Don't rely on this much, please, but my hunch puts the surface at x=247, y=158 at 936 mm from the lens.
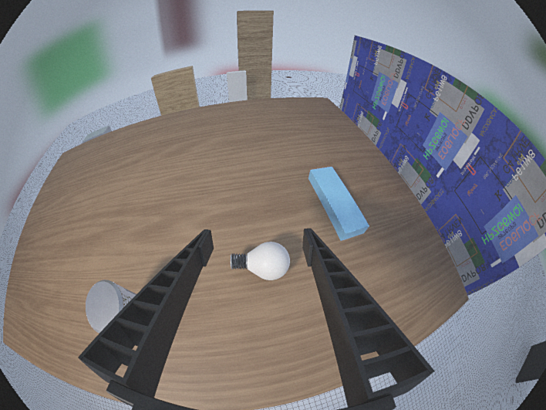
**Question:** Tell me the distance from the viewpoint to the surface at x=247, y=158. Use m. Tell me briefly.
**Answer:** Close to 0.483 m.

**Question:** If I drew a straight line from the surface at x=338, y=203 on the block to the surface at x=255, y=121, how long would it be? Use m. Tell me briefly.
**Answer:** Straight line: 0.399 m.

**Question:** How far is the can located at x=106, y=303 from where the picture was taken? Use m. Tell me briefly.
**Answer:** Somewhere near 0.159 m.

